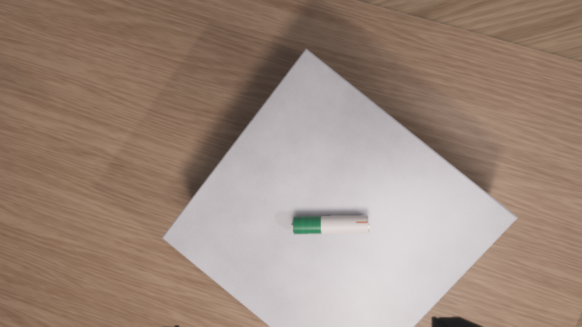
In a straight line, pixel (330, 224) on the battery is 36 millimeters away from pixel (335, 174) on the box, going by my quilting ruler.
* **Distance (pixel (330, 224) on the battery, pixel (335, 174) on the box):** 36 millimeters.
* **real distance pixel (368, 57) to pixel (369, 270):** 177 millimeters.
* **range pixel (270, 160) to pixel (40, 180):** 259 millimeters.
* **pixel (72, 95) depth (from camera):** 453 millimeters.
